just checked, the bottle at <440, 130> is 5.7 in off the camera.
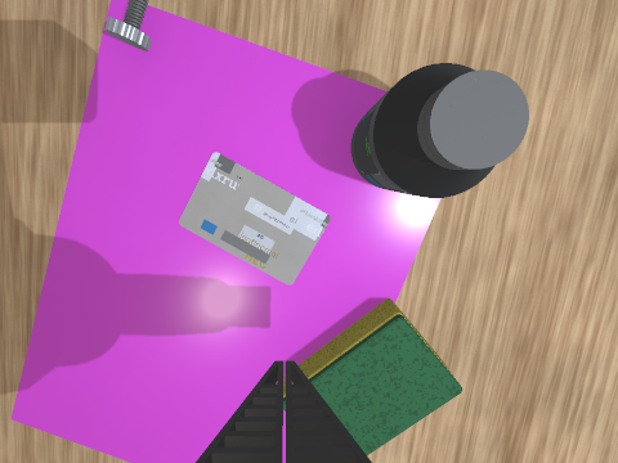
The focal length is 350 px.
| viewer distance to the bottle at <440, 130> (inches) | 5.7 |
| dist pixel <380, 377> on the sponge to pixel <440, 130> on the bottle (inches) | 7.6 |
